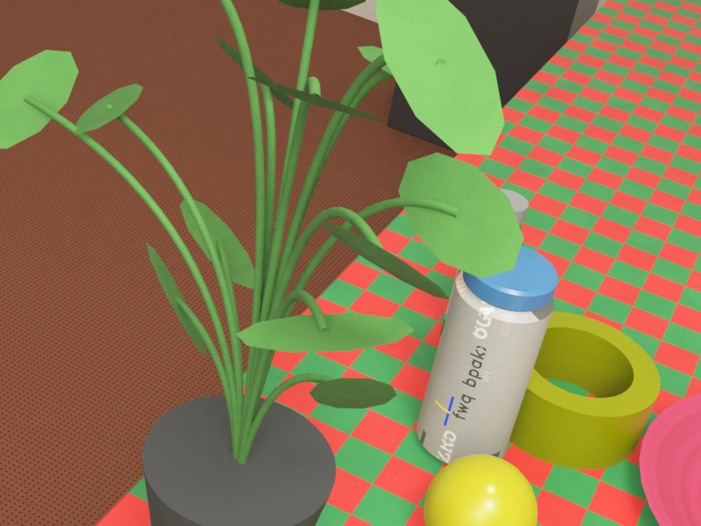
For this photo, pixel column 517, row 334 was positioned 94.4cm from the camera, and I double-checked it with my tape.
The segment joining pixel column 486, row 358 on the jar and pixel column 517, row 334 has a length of 3.6cm.
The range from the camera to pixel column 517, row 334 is 94.4cm.
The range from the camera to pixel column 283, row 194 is 66cm.
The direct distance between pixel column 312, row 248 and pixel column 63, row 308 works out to 74.6cm.
